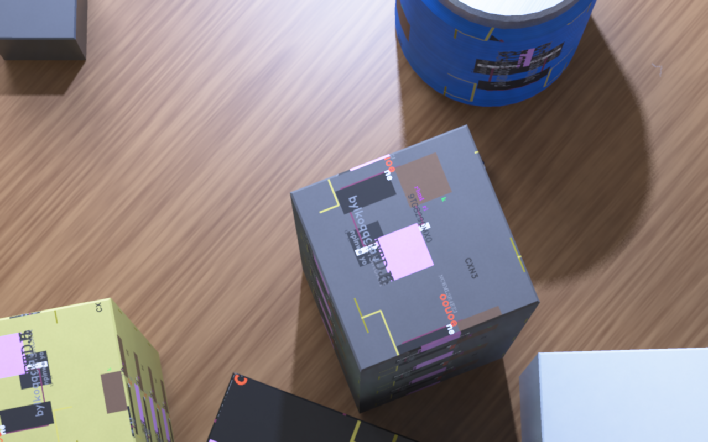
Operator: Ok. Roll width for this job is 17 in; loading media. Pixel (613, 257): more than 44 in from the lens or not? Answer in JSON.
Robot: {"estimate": false}
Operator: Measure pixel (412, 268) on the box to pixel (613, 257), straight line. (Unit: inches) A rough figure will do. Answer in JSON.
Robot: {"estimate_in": 8}
